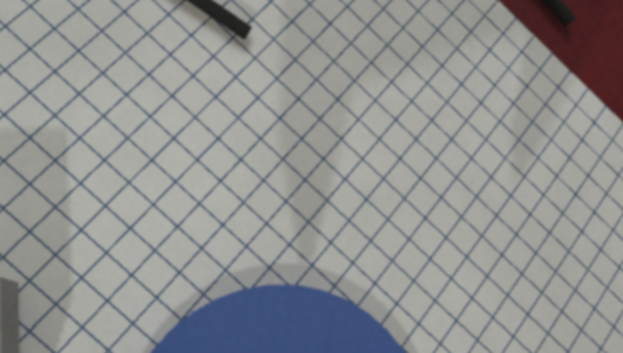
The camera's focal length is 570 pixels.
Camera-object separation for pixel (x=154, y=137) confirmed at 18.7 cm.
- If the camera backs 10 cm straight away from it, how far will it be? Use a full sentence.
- It works out to 28.7 cm.
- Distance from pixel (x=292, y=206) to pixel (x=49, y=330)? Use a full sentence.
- A string stretched from pixel (x=49, y=330) to pixel (x=292, y=206) would measure 8.7 cm.
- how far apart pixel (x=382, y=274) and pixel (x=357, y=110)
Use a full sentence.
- Between pixel (x=382, y=274) and pixel (x=357, y=110), the distance is 6 cm.
